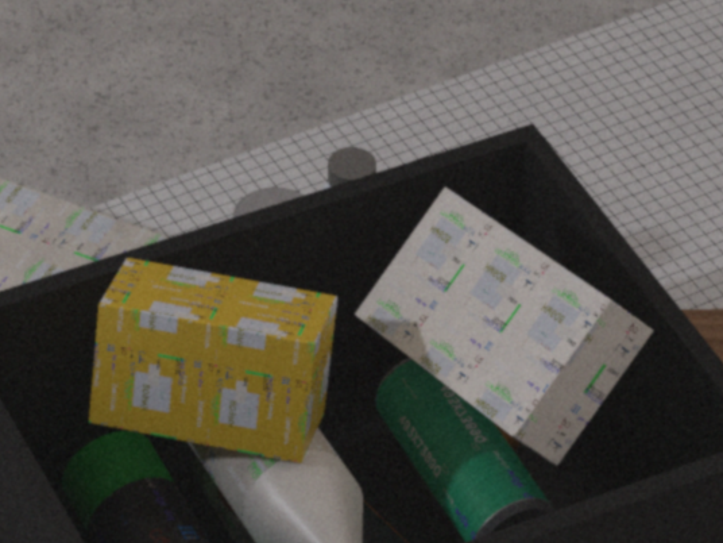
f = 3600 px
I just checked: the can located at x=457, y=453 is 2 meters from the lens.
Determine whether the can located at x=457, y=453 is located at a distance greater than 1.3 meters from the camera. yep
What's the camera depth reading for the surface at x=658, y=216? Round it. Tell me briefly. 2.3 meters from the camera.
